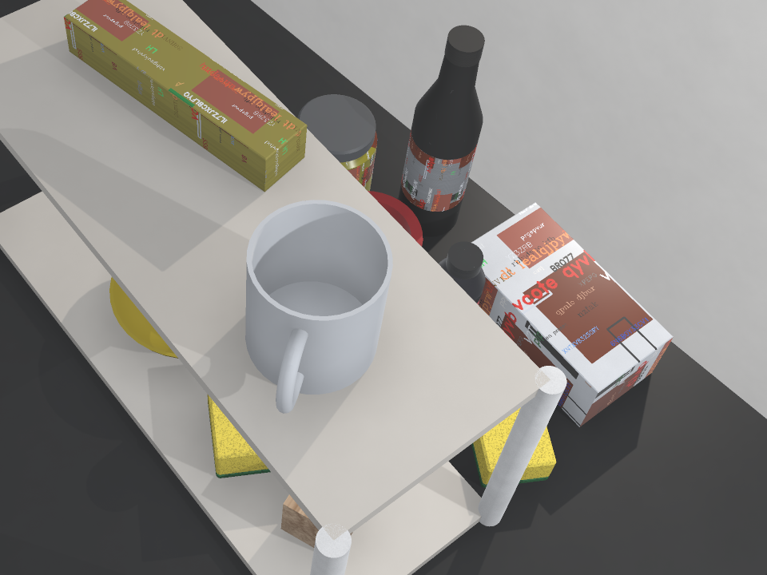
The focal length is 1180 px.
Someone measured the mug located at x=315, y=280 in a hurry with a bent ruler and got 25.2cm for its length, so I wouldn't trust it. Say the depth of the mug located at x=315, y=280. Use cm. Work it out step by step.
Physical size ≈ 12.3 cm
Endpoints: (317, 393), (320, 200)
Size in pixels = √((320 − 317)² + (393 − 200)²) = 193 px
Distance = focal length × physical size / size in pixels = 1180 × 12.3 / 193 = 75.2 cm
